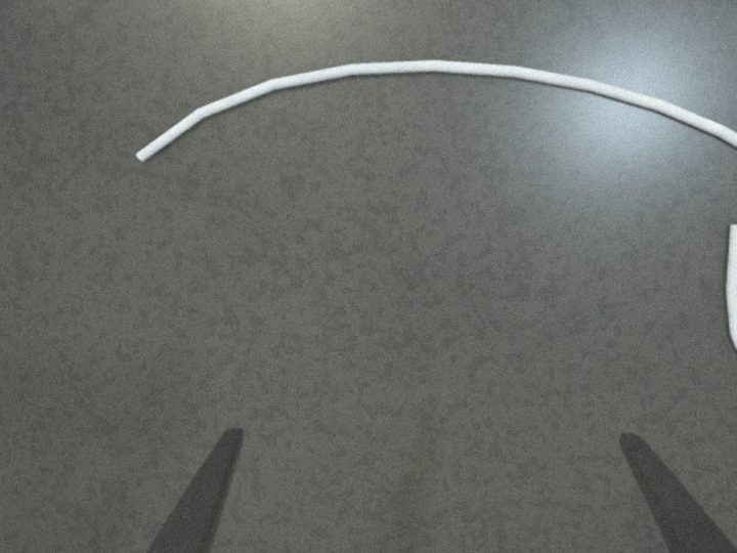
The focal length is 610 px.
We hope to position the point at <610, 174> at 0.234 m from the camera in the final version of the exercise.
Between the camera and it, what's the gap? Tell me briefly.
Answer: 0.233 m.
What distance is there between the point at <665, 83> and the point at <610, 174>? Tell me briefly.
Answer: Roughly 0.038 m.
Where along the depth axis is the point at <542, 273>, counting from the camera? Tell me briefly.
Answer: Maybe 0.24 m.
